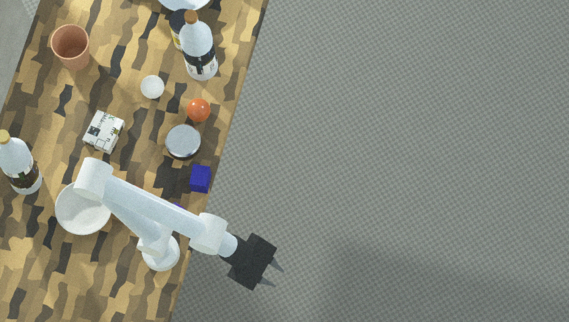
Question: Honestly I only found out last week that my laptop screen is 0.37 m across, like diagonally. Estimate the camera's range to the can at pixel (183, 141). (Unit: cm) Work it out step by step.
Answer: Physical size: about 8.4 cm
Edge pixels: (166, 146), (200, 137)
Size in the image = sqrt((200 - 166)^2 + (146 - 137)^2) = 35 px
Focal length: about 1820 px
Distance = focal length * physical size / size in the image = 1820 * 8.4 / 35 = 436.8 cm
